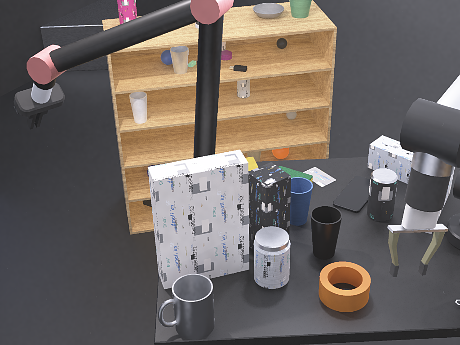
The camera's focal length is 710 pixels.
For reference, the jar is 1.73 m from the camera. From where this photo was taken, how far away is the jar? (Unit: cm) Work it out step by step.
Distance from the camera ≈ 173.0 cm, as given
There's nothing to calculate: the depth is 173.0 cm.
